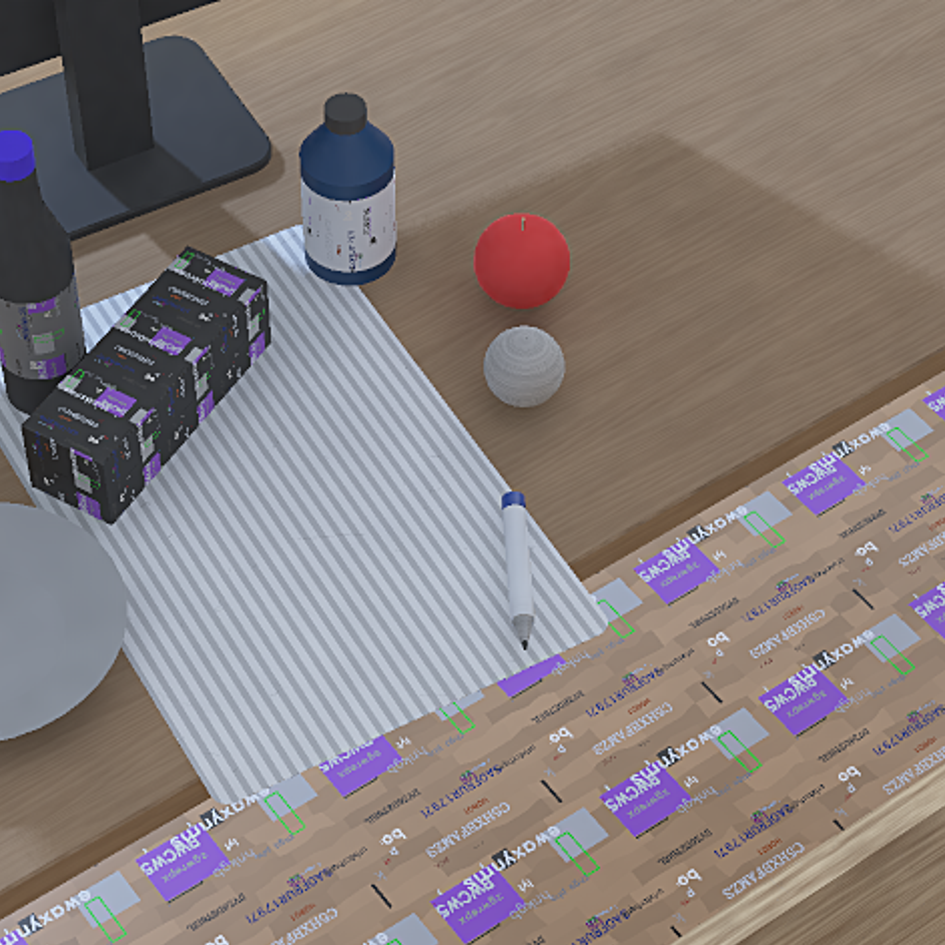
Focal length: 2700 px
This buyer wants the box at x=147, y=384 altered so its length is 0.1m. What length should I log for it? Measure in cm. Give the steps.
Depth ≈ 186.4 cm
Edges: (49, 495), (244, 271)
Span in the image = √((244 − 49)² + (495 − 271)²) = 297 px
Physical span = depth × span in the image / focal length = 186.4 × 297 / 2700 = 20.5 cm
